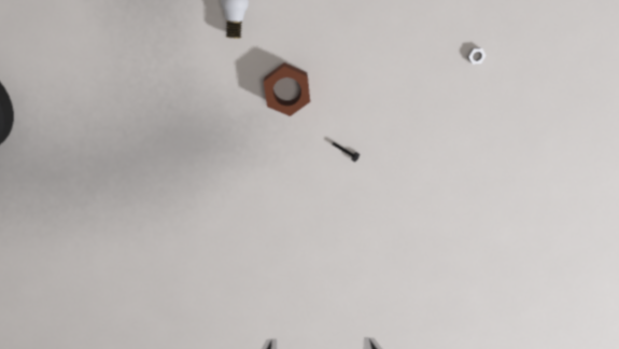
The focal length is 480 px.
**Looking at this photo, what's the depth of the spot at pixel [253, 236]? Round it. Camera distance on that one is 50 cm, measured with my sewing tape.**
50 cm

